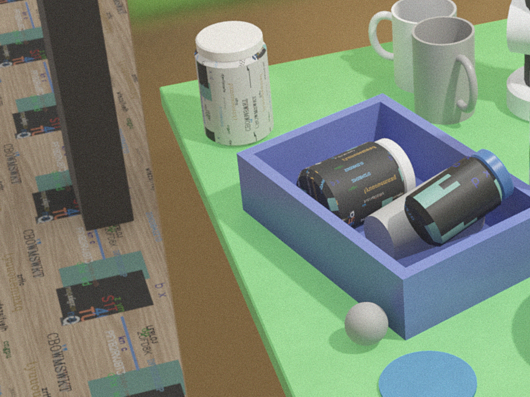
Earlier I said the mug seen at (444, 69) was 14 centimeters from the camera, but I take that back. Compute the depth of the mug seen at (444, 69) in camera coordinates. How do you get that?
Physical span ≈ 13.1 cm
Edge pixels: (443, 16), (446, 124)
Span in pixels = √((446 − 443)² + (124 − 16)²) = 108 px
Focal length ≈ 1480 px
Distance from the camera = focal length × physical span ÷ span in pixels = 1480 × 13.1 ÷ 108 = 179.5 cm
